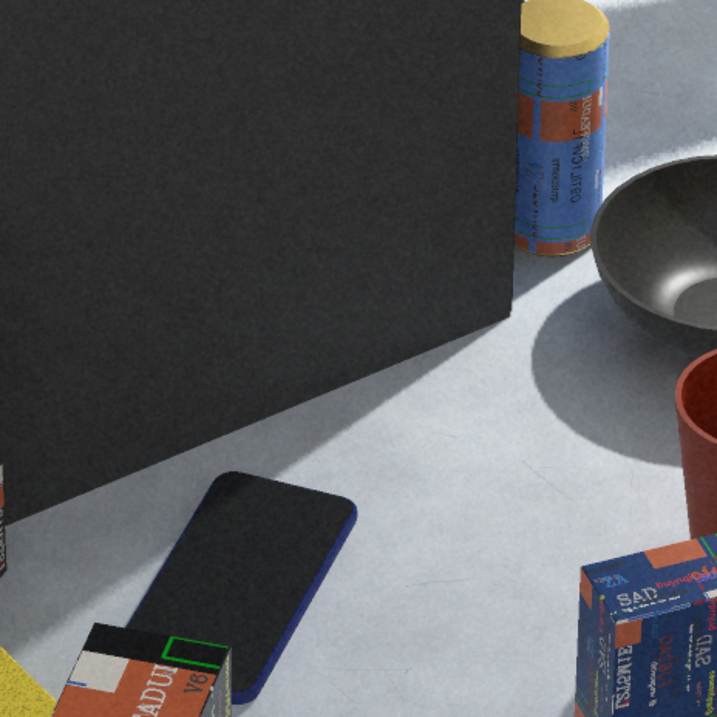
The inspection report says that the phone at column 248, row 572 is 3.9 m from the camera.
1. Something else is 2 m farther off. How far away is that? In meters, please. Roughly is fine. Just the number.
5.9
